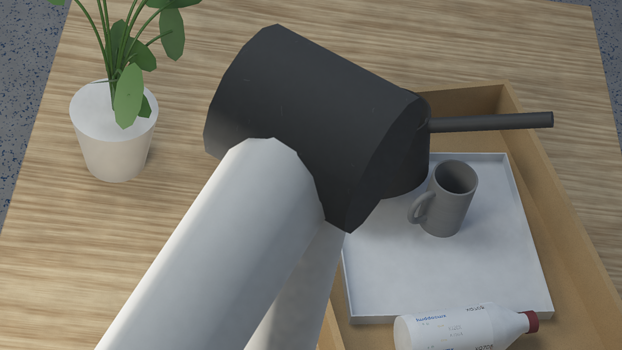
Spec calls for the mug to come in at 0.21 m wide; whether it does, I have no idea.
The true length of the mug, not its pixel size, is 0.11 m.
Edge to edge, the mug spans 0.06 m.
